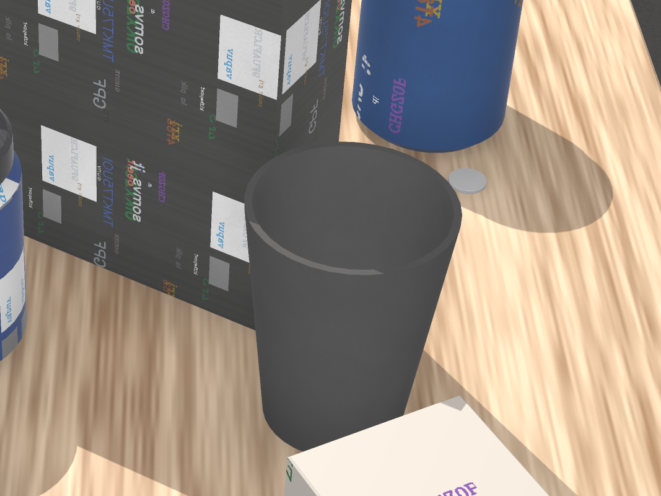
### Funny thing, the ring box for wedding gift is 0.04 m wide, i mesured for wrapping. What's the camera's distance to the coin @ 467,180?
0.915 m

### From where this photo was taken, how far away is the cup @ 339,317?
0.706 m

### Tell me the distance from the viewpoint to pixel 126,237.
0.828 m

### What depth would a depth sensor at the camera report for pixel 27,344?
0.804 m

